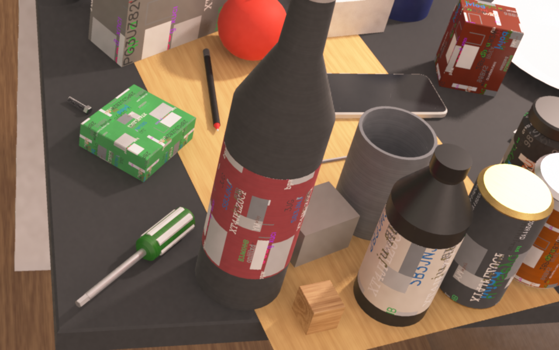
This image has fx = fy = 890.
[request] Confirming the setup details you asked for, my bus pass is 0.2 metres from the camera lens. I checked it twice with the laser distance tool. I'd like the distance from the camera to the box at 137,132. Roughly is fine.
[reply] 0.83 metres
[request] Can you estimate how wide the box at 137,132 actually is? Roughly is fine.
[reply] 0.08 metres
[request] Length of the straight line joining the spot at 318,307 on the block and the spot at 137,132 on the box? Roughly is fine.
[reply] 0.25 metres
